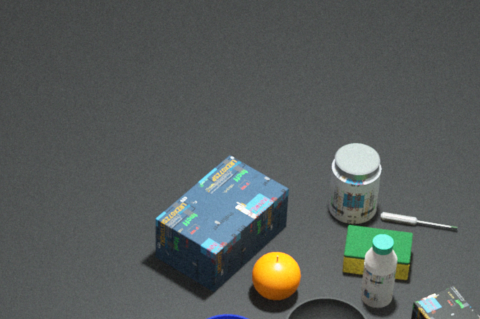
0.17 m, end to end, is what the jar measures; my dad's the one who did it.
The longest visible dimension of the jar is 0.17 m.
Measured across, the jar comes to 0.1 m.
